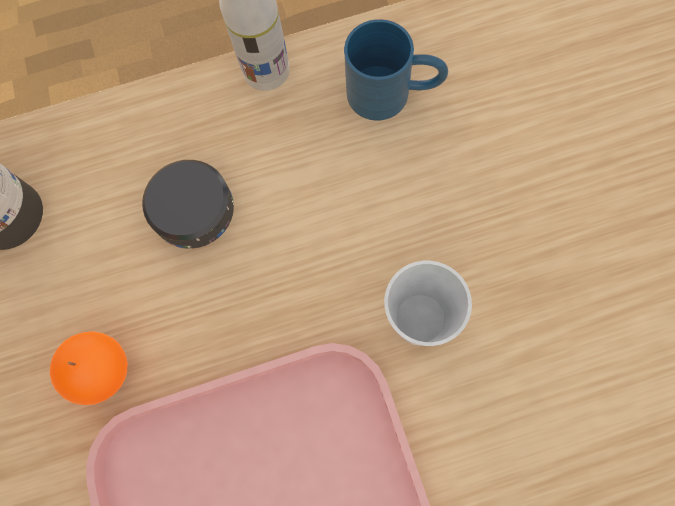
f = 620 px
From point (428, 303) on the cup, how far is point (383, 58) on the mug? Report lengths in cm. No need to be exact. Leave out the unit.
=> 26
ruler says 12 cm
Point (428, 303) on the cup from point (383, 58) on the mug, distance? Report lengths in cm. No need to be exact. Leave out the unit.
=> 12
